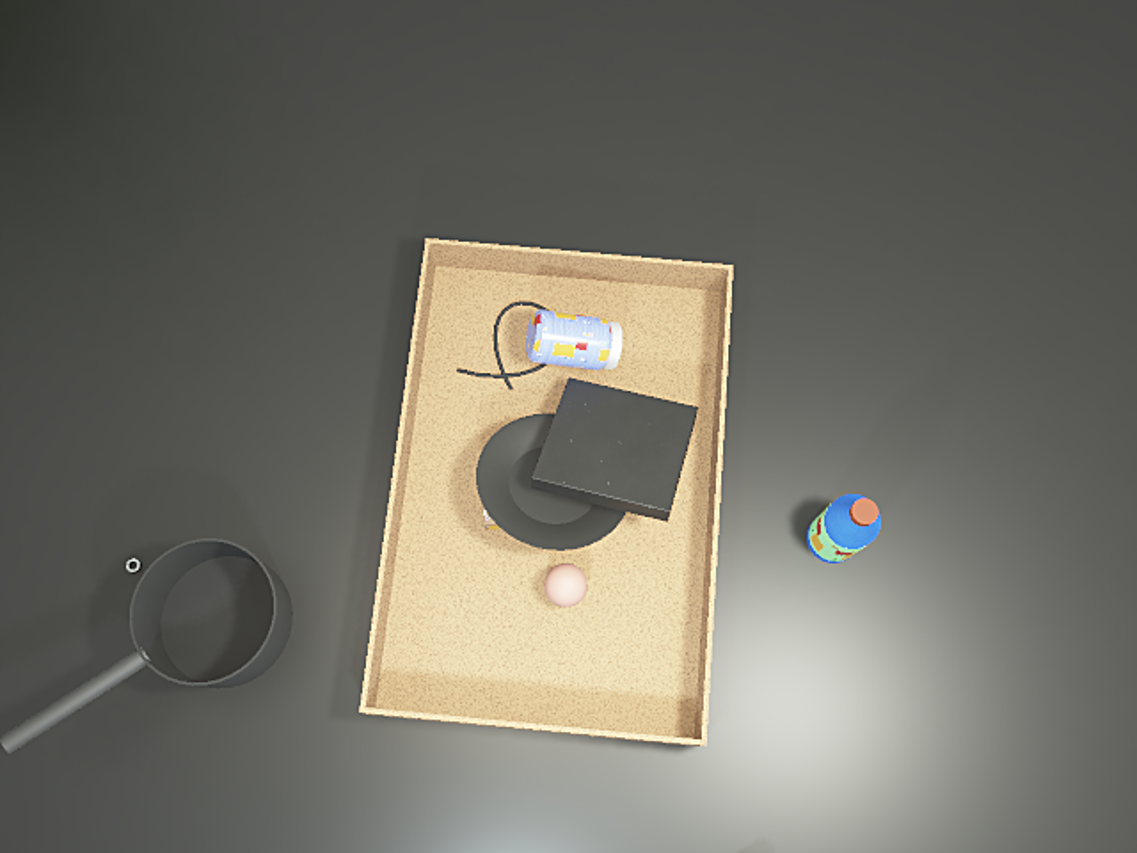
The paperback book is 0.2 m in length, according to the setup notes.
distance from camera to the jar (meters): 1.43
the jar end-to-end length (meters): 0.12
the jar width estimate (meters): 0.07
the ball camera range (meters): 1.37
